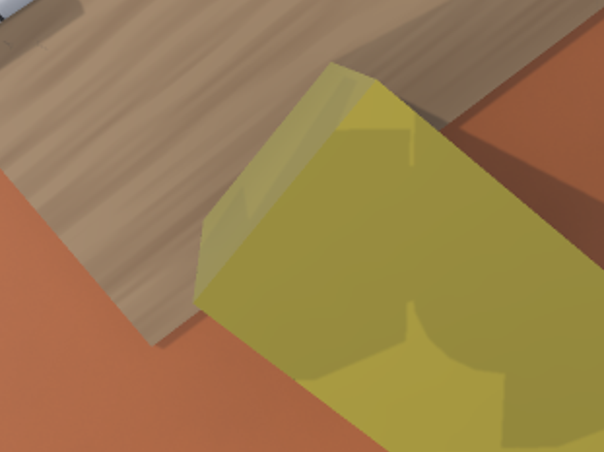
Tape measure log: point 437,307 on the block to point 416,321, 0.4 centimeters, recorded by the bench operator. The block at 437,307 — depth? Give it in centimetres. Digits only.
15.4
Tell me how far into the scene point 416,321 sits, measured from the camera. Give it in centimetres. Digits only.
15.4
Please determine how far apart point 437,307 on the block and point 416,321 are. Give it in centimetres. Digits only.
0.4
